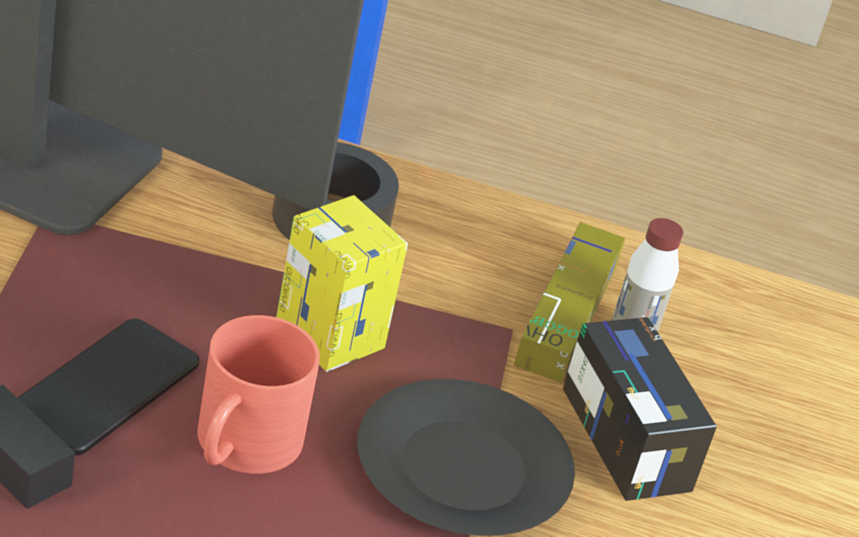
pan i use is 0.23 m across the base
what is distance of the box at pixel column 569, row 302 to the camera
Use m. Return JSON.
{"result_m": 1.73}
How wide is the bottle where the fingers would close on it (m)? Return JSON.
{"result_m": 0.04}
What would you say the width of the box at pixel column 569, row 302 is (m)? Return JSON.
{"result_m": 0.05}
